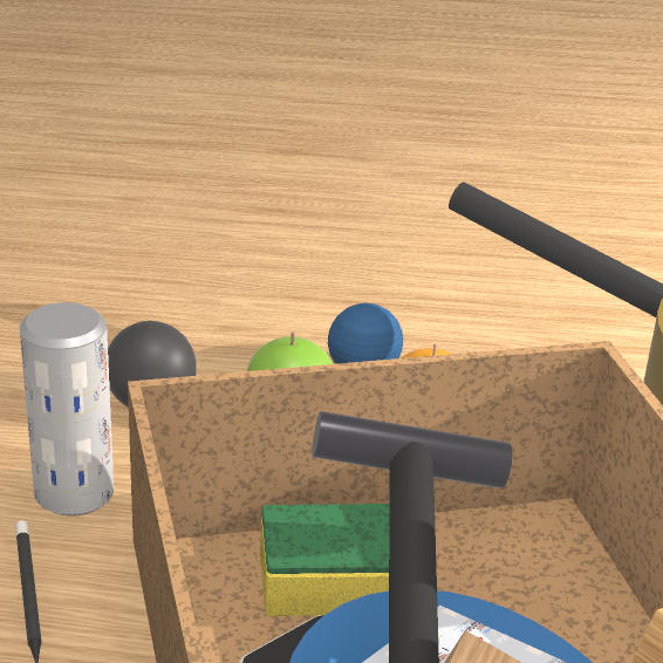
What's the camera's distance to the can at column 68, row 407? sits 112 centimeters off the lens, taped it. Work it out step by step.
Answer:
Distance from the camera ≈ 112.0 cm (from the question)
So the depth is 112.0 cm.
